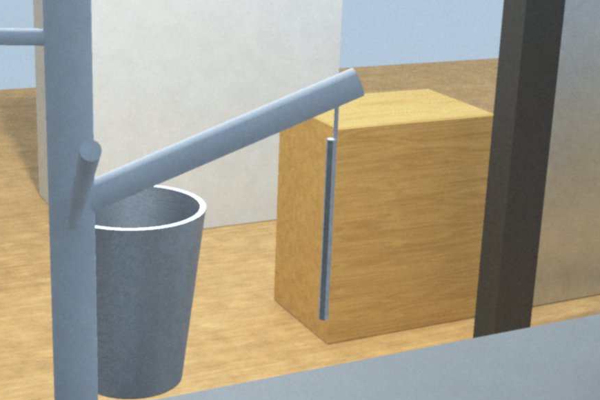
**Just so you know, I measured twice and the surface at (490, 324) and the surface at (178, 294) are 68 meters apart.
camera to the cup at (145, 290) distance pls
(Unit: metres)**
~0.566 meters

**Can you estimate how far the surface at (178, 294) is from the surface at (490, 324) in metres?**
That 68 meters doesn't fit this picture. I'd estimate 2.042 meters.

